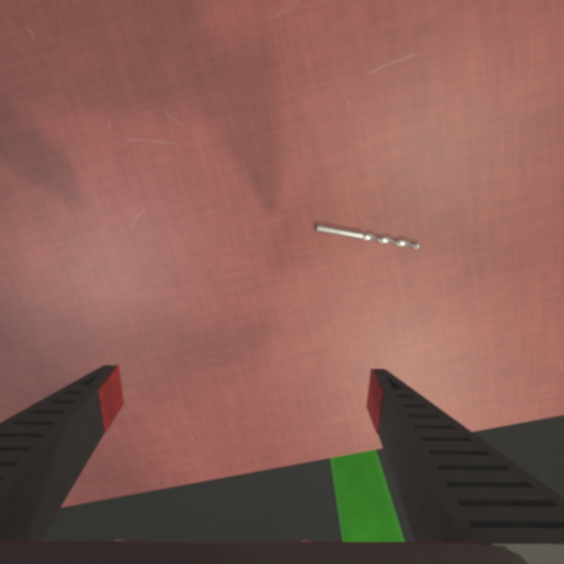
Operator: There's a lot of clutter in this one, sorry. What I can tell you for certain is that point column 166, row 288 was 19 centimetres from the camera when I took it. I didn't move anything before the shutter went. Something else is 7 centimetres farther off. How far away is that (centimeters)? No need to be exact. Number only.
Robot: 26
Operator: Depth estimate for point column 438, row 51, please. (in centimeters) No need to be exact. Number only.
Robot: 15
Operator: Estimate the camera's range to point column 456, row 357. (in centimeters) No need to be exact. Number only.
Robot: 20
